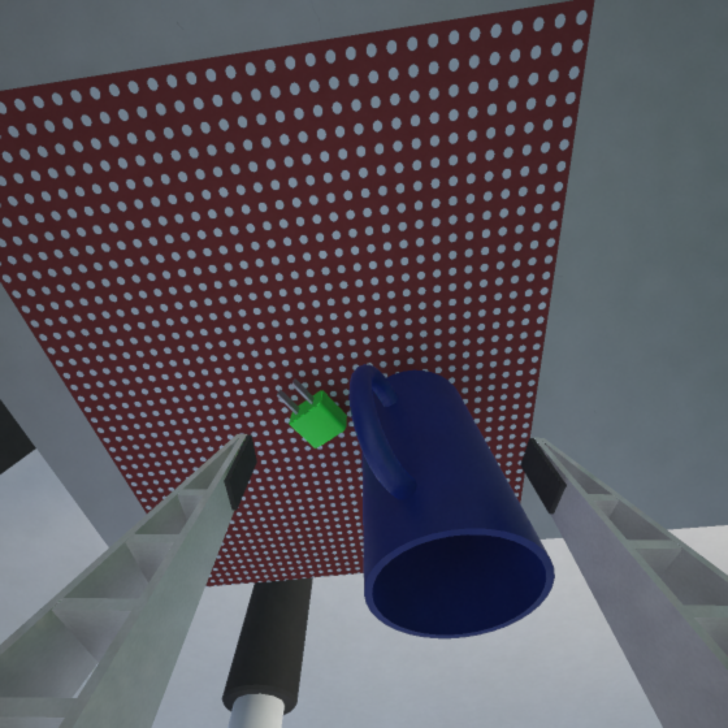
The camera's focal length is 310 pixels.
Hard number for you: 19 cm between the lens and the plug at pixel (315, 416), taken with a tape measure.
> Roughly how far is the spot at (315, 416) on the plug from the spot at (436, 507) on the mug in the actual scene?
10.1 cm
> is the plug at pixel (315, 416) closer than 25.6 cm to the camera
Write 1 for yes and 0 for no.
1
